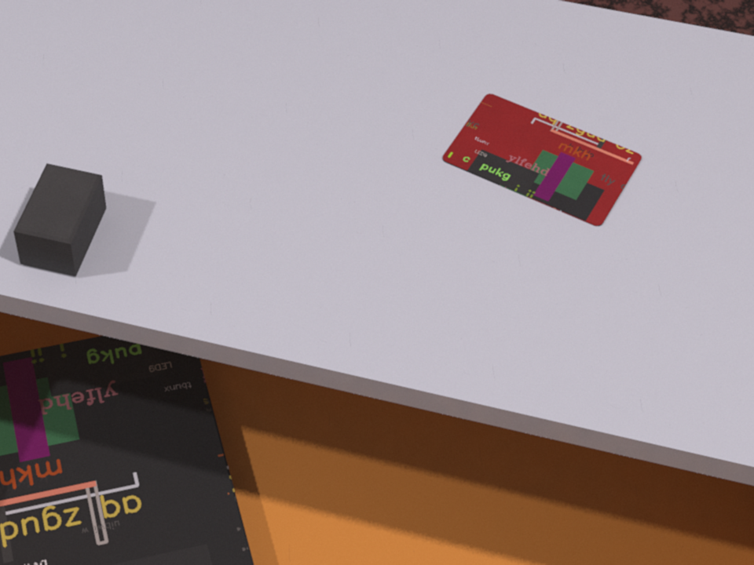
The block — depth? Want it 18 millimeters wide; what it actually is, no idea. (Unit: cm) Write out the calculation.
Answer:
True size ~ 3.5 cm
Opposite edges: (27, 204), (94, 234)
Apparent size = sqrt((94 - 27)**2 + (234 - 204)**2) = 73 px
Focal length ~ 1560 px
Depth = focal length * true size / apparent size = 1560 * 3.5 / 73 = 74.8 cm
